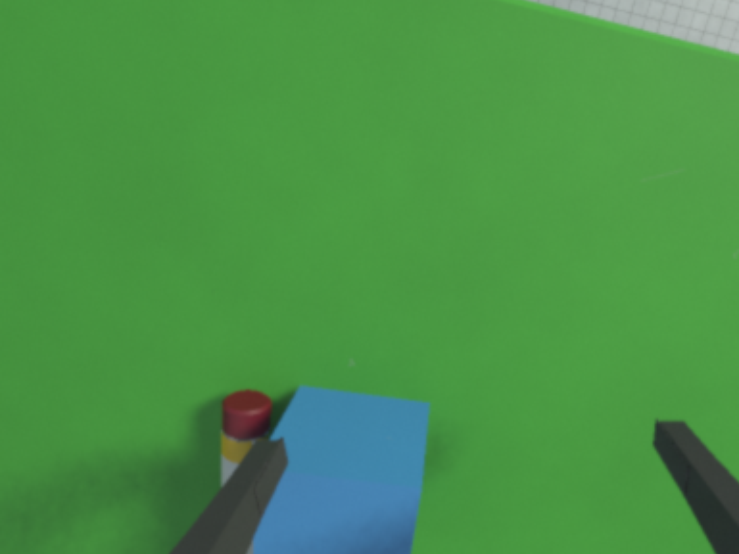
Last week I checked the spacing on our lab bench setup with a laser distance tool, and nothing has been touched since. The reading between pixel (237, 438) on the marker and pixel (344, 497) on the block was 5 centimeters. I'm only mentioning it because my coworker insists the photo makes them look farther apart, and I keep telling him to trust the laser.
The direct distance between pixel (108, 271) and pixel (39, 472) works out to 8.9 centimeters.
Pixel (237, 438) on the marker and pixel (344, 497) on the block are 5 centimeters apart.
